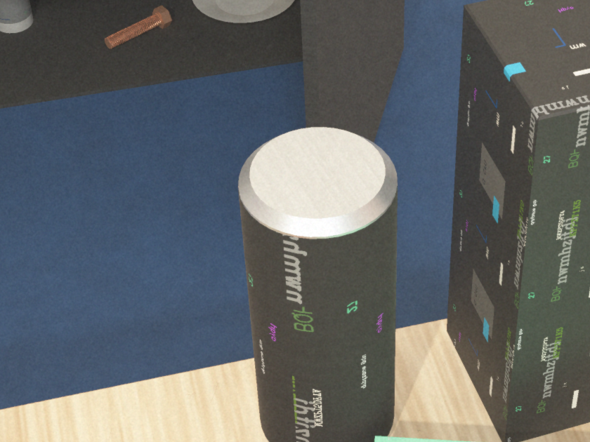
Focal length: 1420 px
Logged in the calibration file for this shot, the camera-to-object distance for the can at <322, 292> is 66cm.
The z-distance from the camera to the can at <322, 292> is 66cm.
